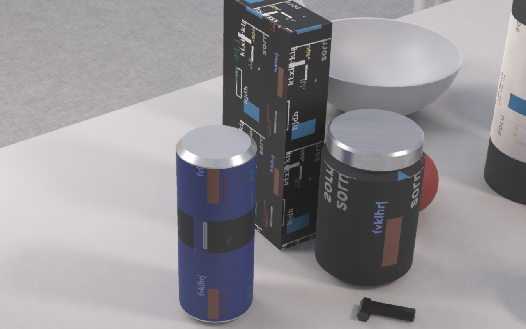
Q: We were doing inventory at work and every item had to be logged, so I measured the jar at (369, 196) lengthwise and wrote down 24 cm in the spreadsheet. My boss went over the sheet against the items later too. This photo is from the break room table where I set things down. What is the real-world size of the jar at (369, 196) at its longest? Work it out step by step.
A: True size ≈ 24.0 cm (given)
So the length is 24.0 cm.
